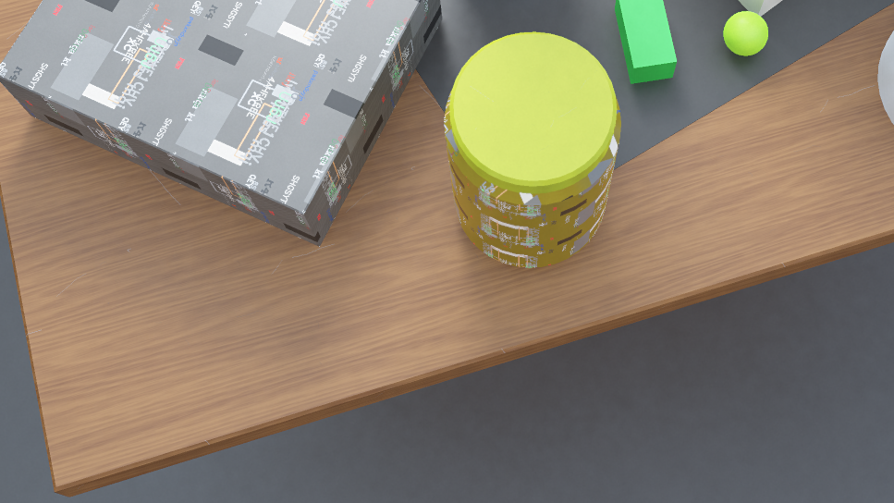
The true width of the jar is 8.4 cm.
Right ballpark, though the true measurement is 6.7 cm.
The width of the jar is 6.7 cm.
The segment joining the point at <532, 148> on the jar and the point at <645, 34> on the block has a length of 14.1 cm.
